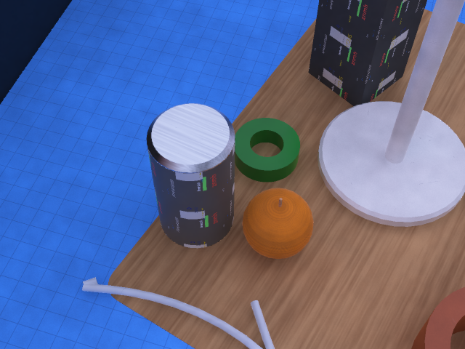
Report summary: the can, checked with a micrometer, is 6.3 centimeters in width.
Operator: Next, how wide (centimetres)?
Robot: 6.3cm
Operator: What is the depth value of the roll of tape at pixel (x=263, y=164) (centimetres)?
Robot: 57.8cm
